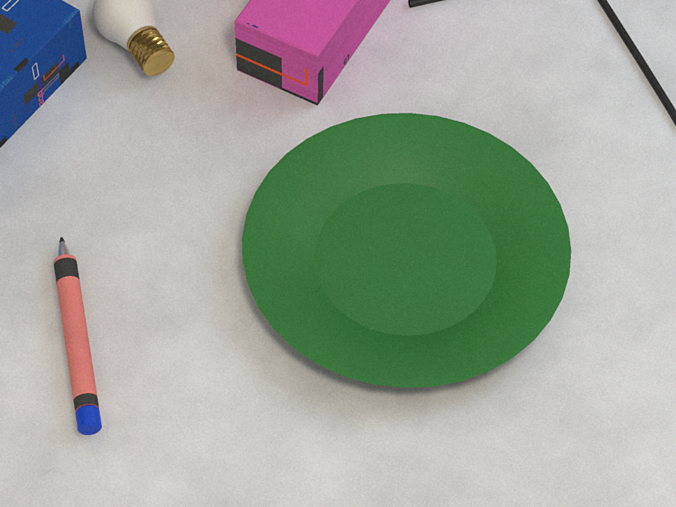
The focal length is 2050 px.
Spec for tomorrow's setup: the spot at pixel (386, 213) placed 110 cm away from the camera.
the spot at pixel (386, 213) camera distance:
91.4 cm.
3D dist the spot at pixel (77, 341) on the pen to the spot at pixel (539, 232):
20.7 cm.
